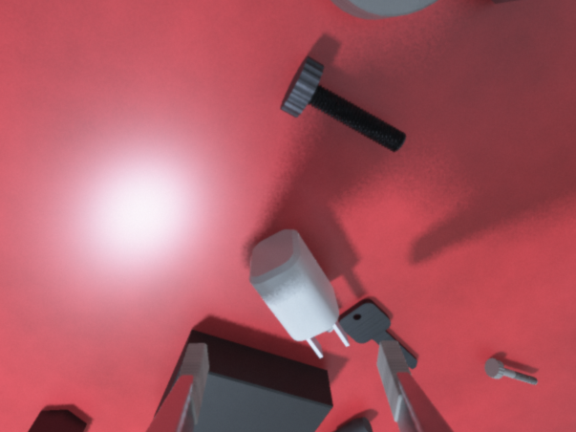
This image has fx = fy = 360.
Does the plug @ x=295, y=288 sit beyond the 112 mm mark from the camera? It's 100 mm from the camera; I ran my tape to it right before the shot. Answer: no
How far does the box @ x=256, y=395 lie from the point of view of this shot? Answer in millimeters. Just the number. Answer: 125
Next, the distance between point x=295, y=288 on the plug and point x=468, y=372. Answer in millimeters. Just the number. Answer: 96
